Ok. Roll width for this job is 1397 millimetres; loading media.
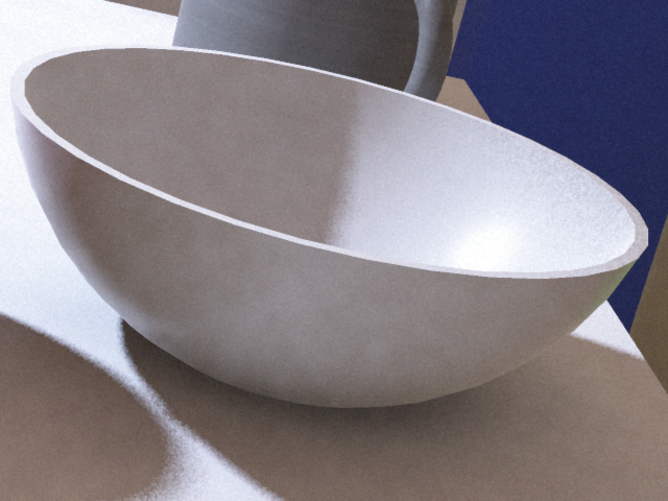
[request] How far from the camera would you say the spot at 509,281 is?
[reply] about 331 millimetres
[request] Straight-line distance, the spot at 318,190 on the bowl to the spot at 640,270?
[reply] about 1547 millimetres
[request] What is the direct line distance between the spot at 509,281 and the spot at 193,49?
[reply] about 141 millimetres
